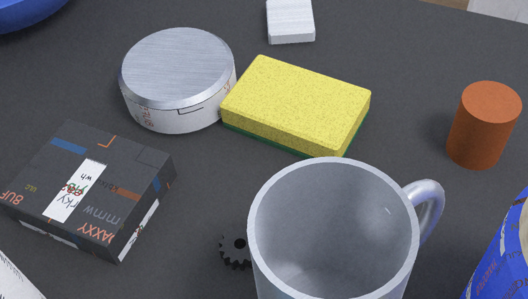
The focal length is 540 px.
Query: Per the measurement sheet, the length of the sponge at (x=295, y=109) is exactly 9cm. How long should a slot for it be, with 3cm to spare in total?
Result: 12cm.
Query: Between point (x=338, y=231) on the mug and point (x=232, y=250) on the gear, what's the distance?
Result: Roughly 7cm.
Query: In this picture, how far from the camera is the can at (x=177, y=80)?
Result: Roughly 37cm.
